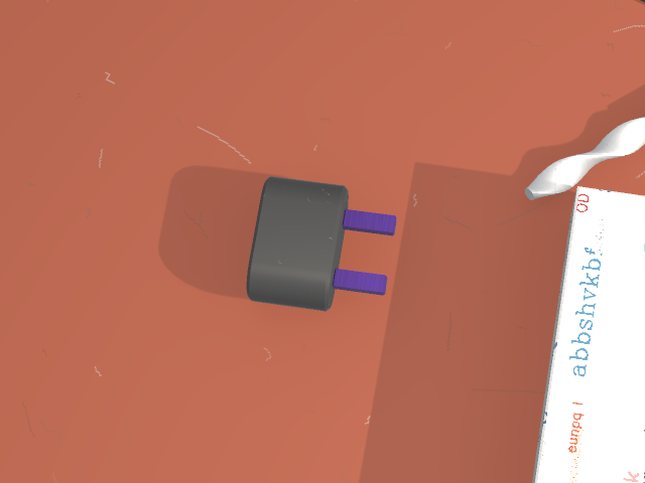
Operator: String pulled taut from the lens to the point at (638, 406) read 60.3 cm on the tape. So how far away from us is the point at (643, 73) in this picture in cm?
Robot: 68.8
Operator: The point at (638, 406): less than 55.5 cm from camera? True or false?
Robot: False
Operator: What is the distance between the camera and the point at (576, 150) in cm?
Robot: 68
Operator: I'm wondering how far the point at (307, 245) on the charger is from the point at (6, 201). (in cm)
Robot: 13.7
